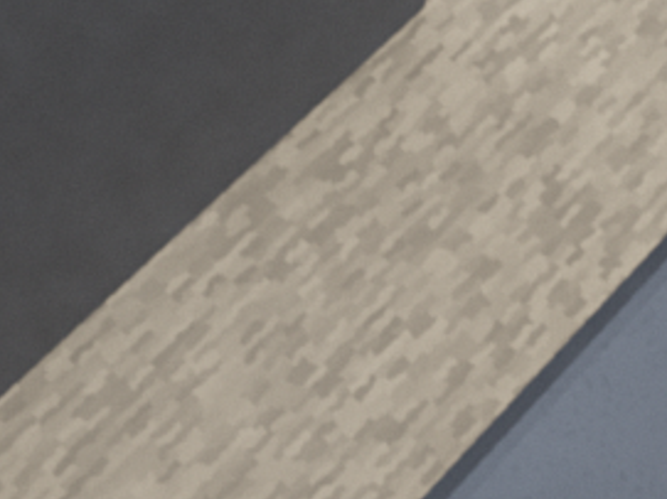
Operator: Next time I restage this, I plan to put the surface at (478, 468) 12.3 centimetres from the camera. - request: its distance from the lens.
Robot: 11.8 centimetres.
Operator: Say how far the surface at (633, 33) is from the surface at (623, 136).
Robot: 14 centimetres.
